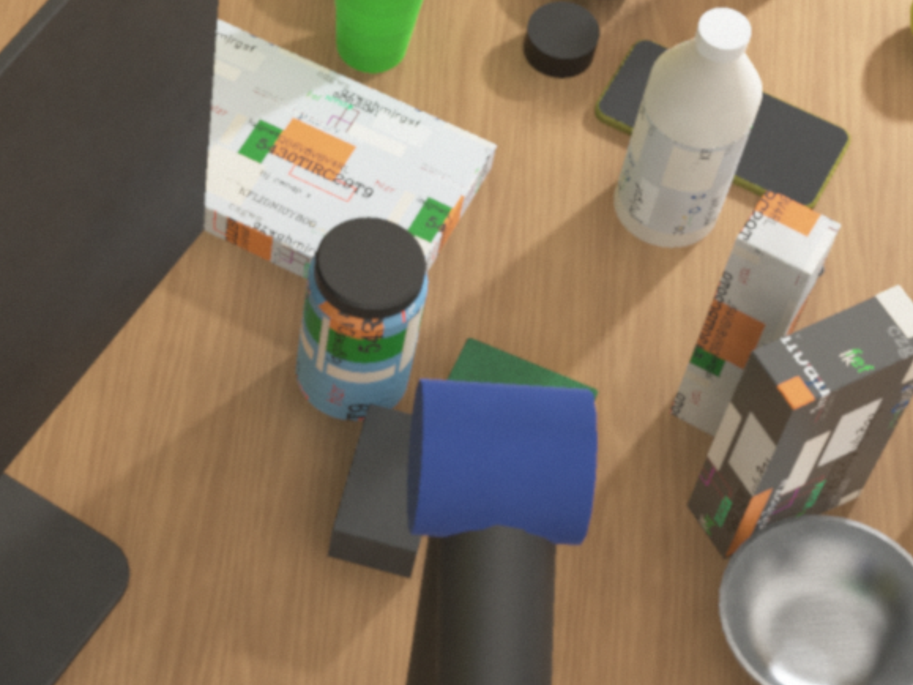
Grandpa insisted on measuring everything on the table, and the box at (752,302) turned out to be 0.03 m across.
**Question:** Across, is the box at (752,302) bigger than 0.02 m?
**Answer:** Yes

